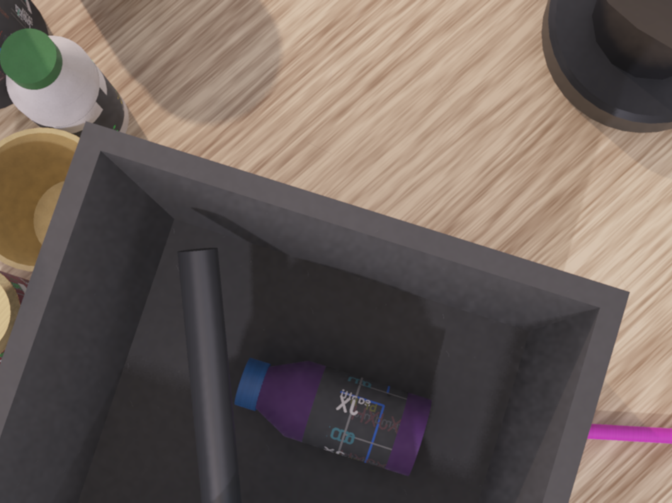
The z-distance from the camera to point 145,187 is 63 centimetres.
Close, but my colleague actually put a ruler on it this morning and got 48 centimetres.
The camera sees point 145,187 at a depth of 48 centimetres.
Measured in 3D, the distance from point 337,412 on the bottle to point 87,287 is 13 centimetres.
